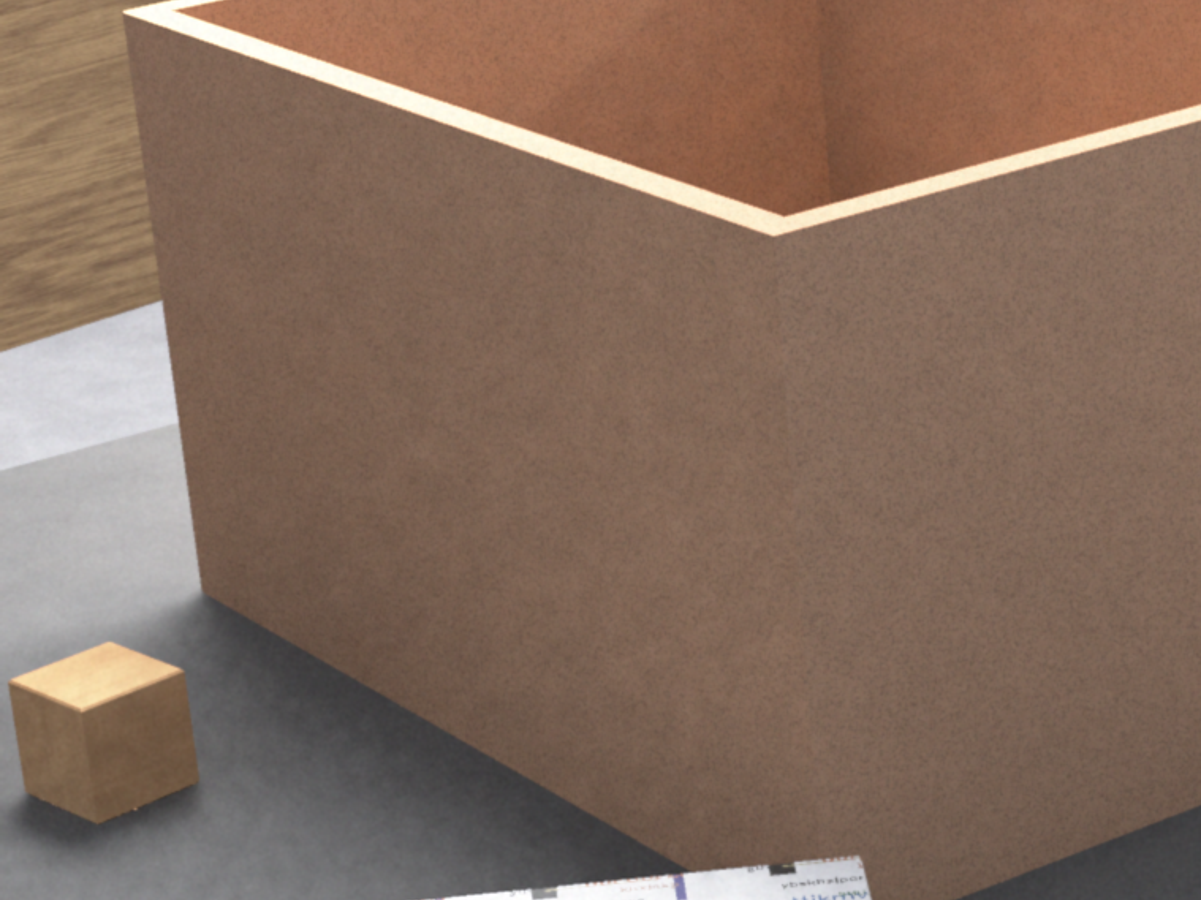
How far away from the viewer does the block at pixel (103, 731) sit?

130 centimeters

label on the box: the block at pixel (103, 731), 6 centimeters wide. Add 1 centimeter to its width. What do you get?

7 centimeters

